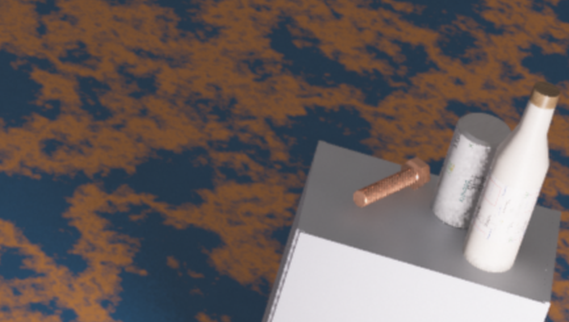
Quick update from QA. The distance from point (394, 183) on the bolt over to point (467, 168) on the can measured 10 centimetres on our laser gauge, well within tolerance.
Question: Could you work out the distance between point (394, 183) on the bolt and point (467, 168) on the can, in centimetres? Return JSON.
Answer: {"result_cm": 10}

